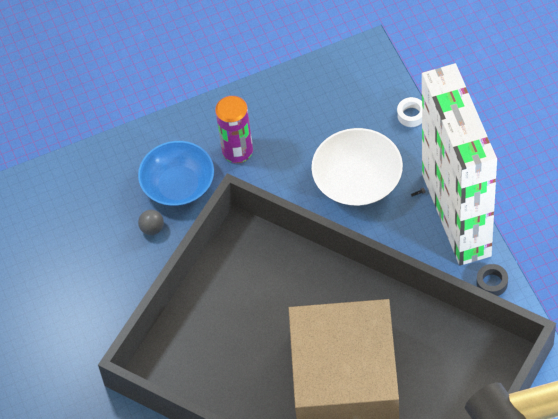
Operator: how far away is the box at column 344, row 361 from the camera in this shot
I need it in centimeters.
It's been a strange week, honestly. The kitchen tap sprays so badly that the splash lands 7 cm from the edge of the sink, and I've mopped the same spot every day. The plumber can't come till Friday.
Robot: Roughly 306 cm
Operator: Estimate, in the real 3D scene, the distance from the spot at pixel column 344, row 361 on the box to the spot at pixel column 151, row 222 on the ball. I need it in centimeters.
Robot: Roughly 43 cm
